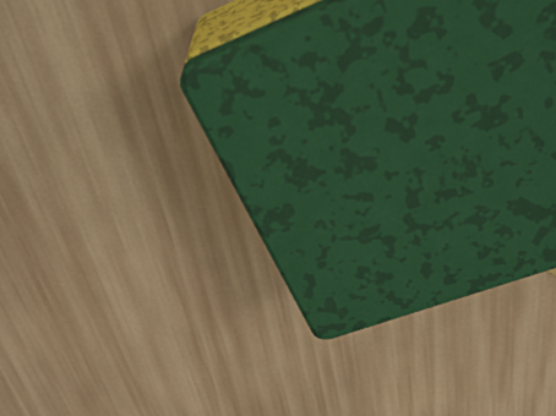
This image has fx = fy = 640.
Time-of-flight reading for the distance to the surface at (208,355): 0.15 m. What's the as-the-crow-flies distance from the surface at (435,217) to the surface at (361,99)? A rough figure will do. 0.02 m
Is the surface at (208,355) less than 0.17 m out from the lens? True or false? true
